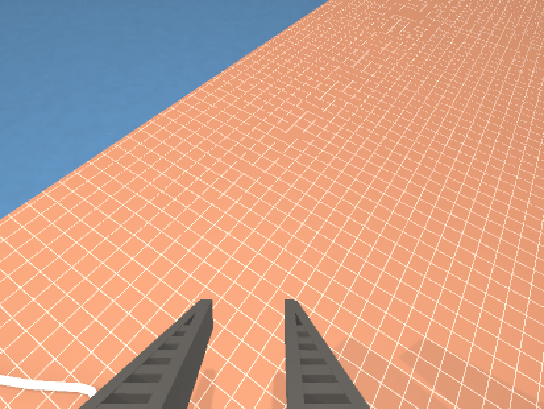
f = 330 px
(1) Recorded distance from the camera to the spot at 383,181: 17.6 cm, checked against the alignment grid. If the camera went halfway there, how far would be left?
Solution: 8.8 cm.
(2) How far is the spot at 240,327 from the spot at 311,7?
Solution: 233.5 cm.
